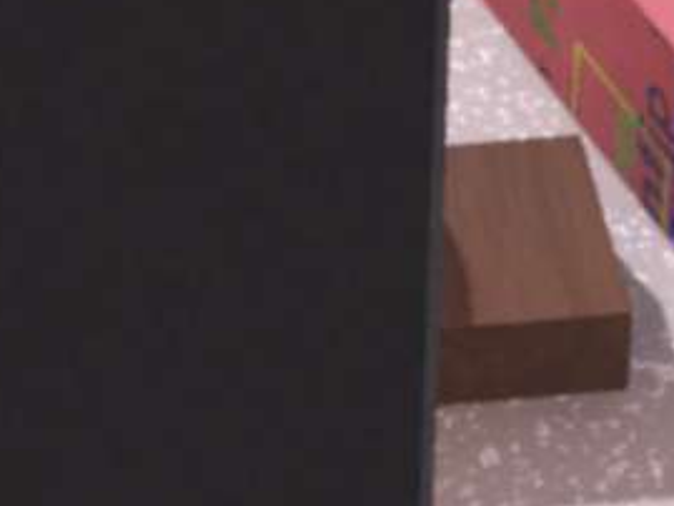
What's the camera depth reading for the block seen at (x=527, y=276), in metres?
about 1.398 metres
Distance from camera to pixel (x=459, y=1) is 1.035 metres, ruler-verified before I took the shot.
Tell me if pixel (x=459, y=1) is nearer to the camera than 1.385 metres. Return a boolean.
true
